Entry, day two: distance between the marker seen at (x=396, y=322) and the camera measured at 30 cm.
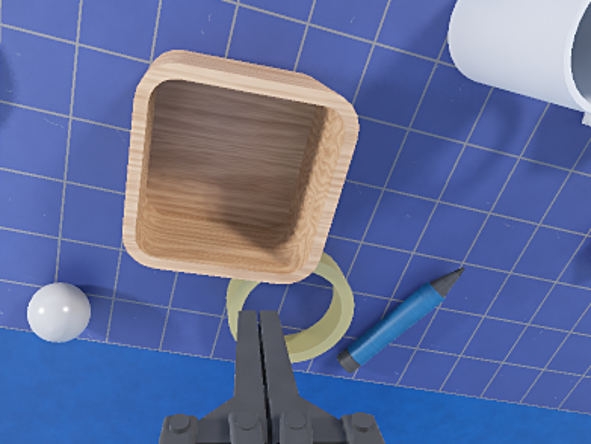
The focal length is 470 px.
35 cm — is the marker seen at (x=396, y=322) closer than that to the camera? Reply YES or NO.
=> YES.
